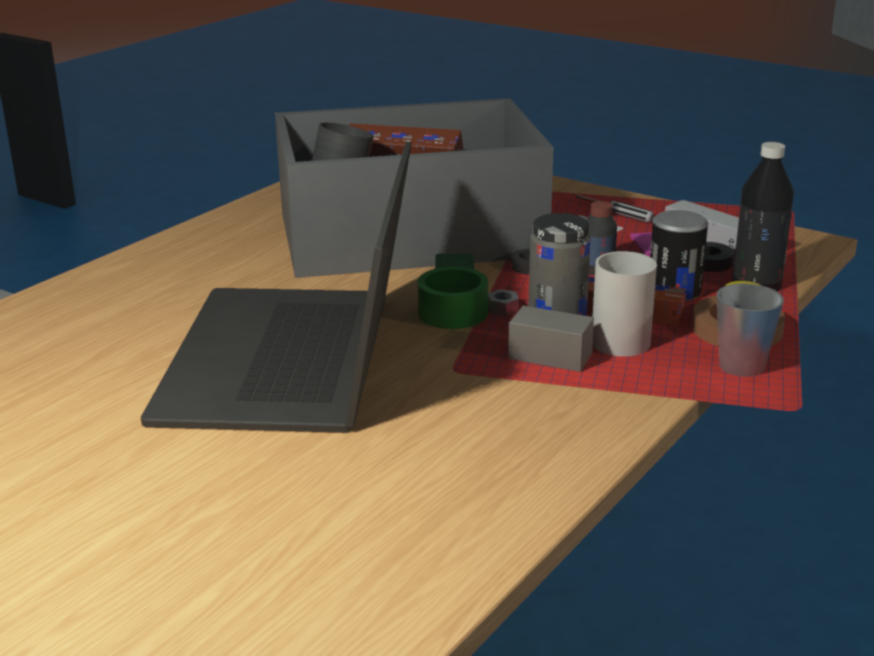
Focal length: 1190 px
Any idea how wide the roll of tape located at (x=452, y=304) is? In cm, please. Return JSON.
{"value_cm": 9}
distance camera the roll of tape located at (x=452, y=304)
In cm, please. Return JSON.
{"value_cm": 156}
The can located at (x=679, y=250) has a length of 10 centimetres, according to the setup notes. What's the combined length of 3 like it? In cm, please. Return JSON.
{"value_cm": 30}
